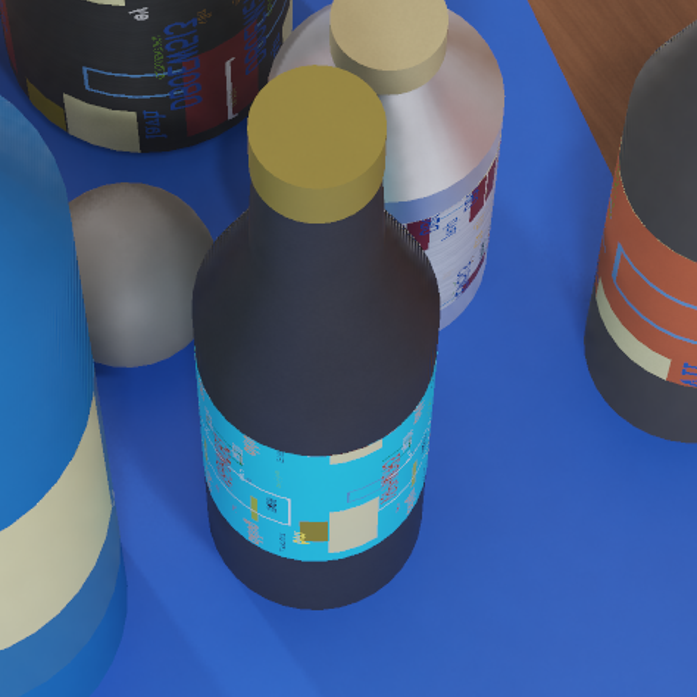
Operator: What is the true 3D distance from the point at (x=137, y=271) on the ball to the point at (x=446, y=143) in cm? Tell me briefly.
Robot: Approximately 9.9 cm.
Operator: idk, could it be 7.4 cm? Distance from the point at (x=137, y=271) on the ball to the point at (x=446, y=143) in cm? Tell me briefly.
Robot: Close to 9.9 cm.
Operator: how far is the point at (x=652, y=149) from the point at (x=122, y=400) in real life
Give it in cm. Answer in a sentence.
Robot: My estimate is 19.9 cm.
